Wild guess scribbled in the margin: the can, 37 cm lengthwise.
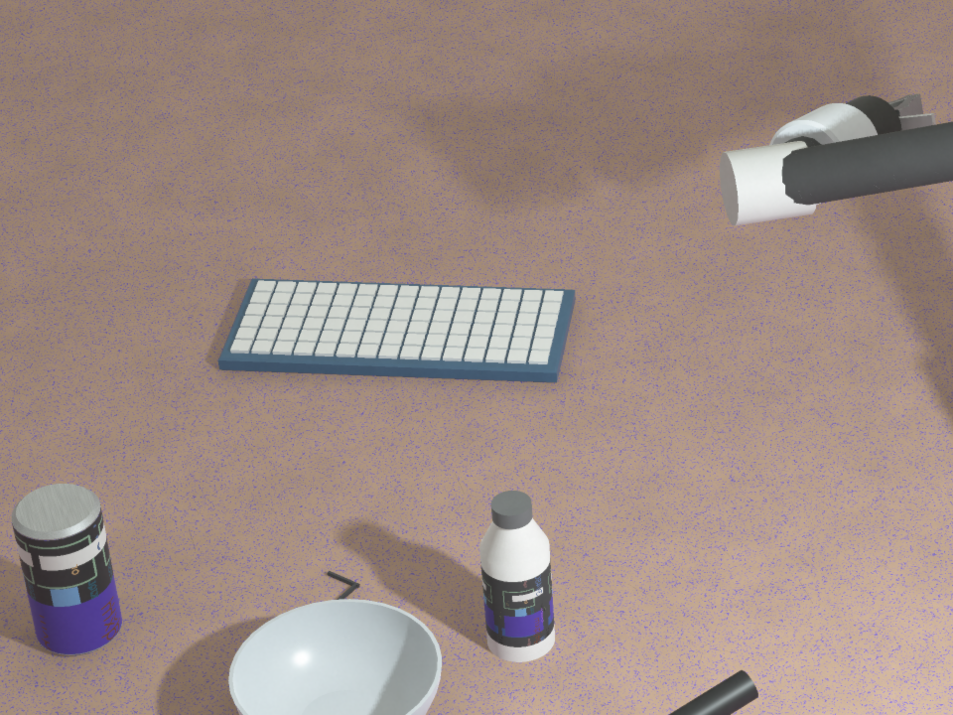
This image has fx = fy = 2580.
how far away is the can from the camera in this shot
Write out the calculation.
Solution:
True size ≈ 13.3 cm
Opposite edges: (50, 484), (82, 653)
Apparent size = √((82 − 50)² + (653 − 484)²) = 172 px
Depth = focal length × true size / apparent size = 2580 × 13.3 / 172 = 199.5 cm
